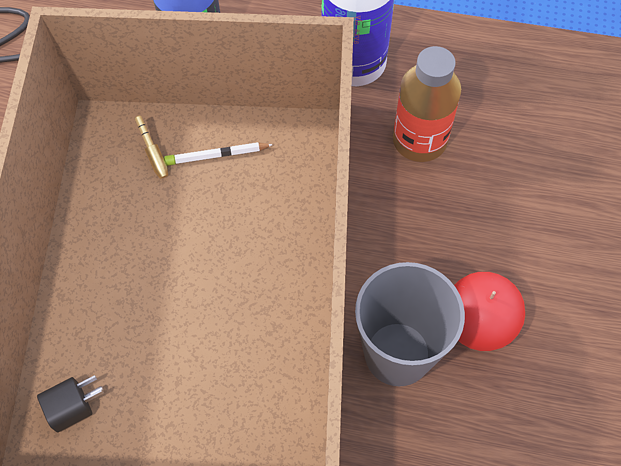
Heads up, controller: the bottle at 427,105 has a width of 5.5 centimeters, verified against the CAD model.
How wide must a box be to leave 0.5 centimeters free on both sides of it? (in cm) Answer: 6.5 centimeters.
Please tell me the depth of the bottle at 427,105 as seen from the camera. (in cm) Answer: 76.3 centimeters.
